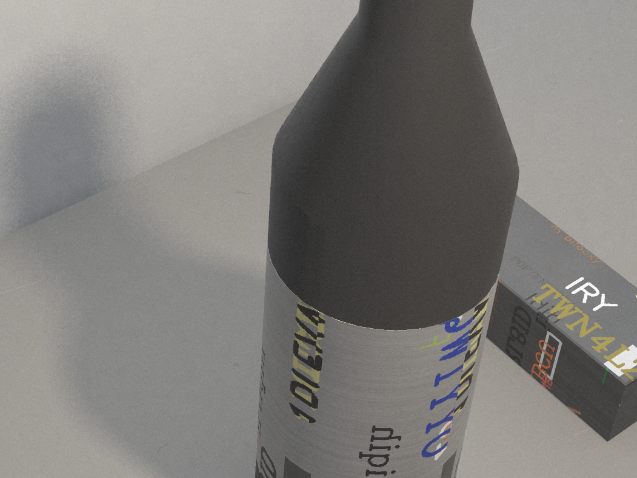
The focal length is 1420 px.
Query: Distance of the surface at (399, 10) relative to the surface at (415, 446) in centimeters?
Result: It comes to 16.3 centimetres.
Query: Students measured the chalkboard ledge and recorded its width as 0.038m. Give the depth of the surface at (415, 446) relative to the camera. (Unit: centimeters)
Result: 47.8 centimetres.
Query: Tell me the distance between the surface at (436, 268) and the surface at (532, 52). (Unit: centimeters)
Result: 40.6 centimetres
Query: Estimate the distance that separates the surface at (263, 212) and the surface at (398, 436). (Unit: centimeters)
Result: Somewhere around 23.8 centimetres.
